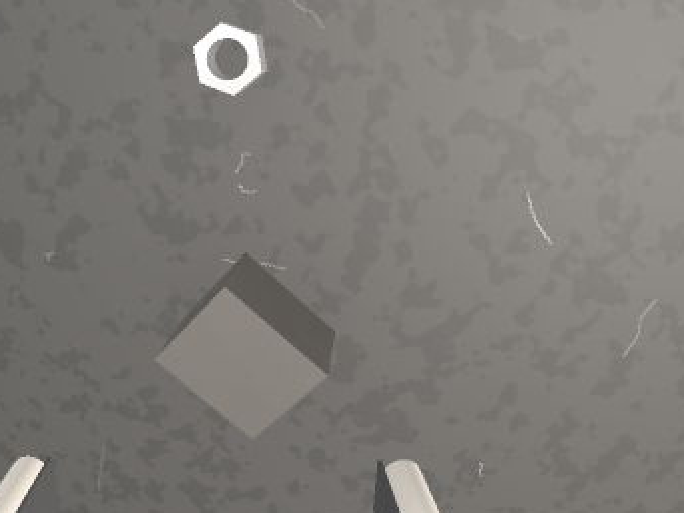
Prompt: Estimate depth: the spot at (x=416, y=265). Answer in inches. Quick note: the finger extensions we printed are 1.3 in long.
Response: Around 5.3 in.

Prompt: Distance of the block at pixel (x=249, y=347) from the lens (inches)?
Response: Around 4.8 in.

